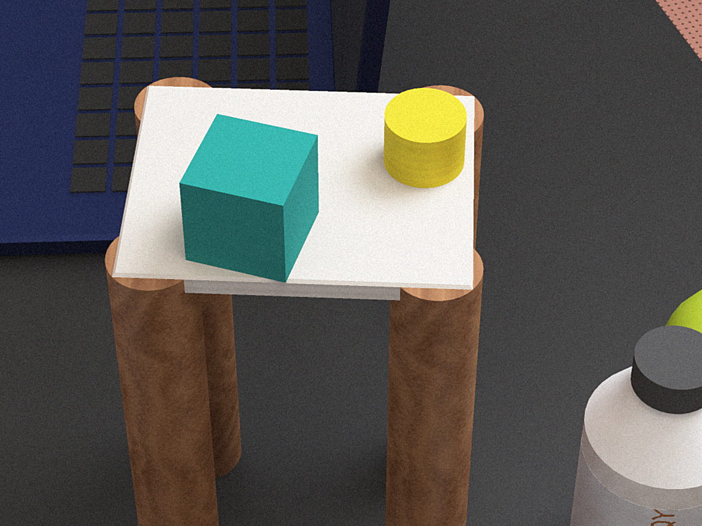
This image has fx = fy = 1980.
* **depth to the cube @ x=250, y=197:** 596mm
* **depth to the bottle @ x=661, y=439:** 691mm
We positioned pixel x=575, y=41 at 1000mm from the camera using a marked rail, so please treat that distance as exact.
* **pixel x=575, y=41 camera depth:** 1000mm
